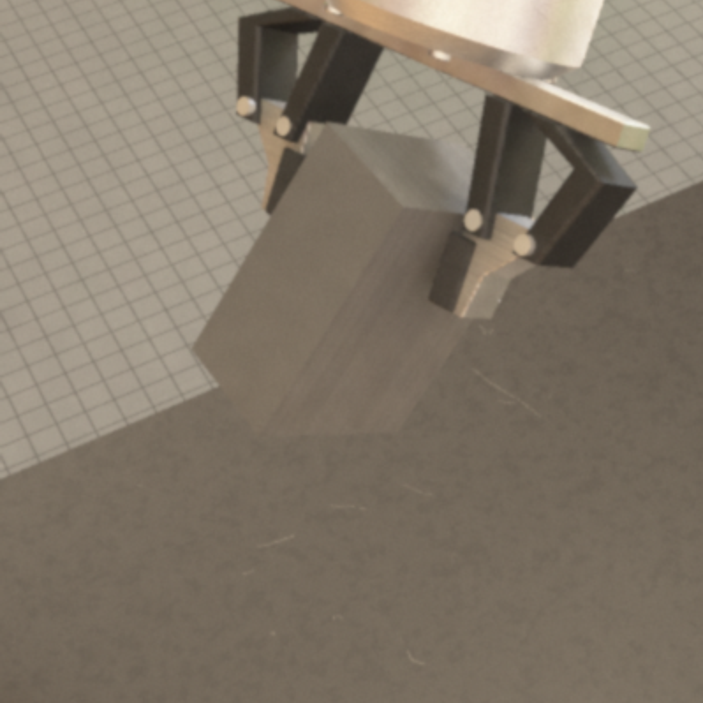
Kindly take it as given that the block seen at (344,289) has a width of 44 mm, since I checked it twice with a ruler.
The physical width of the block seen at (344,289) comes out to 44 mm.
